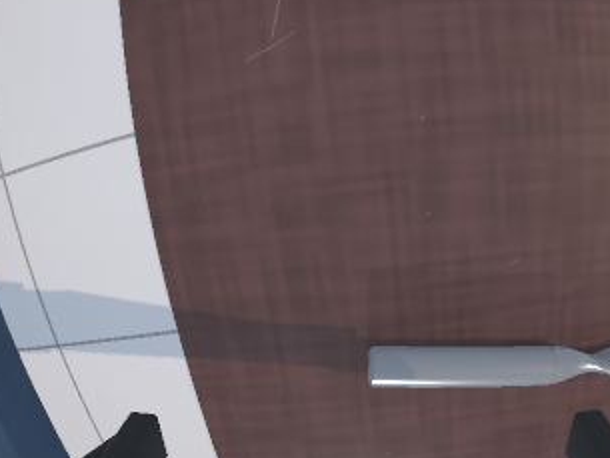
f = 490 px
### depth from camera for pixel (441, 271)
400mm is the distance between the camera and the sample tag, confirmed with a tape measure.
About 117mm.

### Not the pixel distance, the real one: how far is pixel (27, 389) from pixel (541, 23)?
About 649mm.

